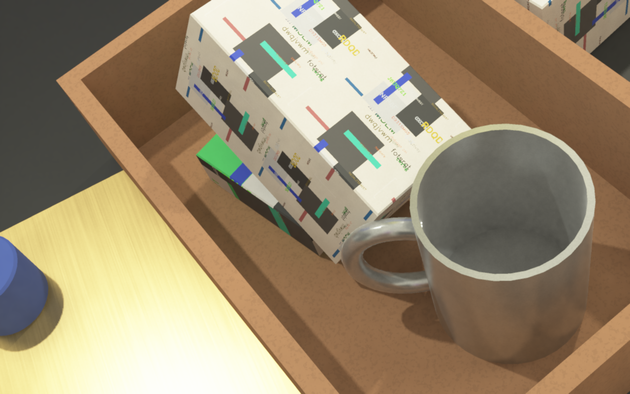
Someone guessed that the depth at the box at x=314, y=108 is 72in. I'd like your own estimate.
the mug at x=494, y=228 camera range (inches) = 18
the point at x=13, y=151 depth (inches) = 22
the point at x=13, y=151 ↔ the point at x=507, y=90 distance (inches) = 12
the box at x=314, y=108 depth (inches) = 16
